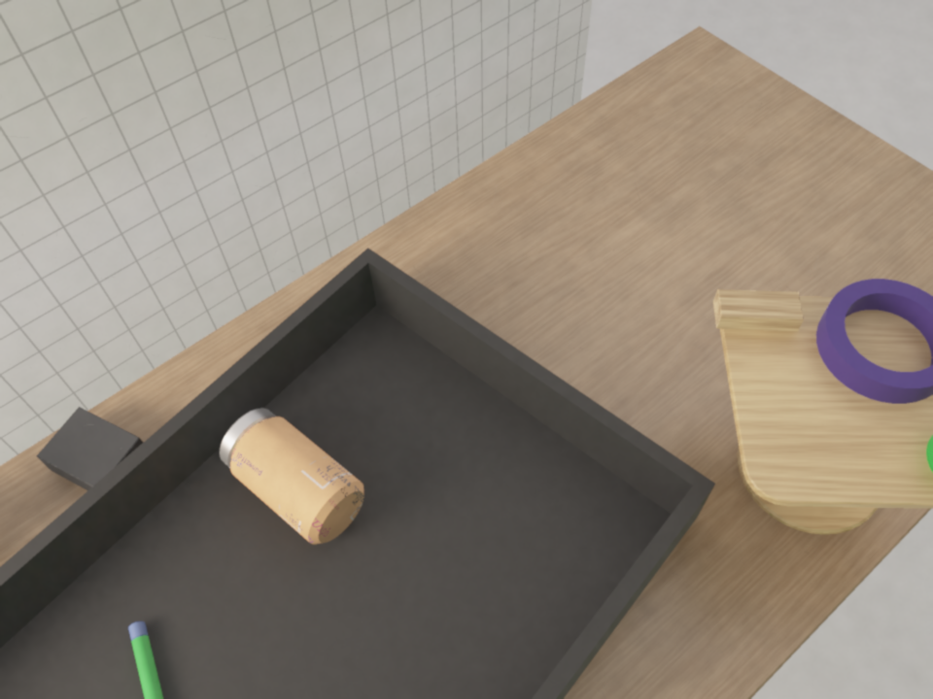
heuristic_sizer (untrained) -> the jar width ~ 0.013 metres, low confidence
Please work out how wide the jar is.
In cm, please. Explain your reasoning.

Depth ≈ 74.0 cm
Endpoints: (265, 503), (316, 446)
Size in pixels = √((316 − 265)² + (503 − 446)²) = 76 px
Focal length ≈ 850 px
Real size = depth × size in pixels / focal length = 74.0 × 76 / 850 = 6.6 cm
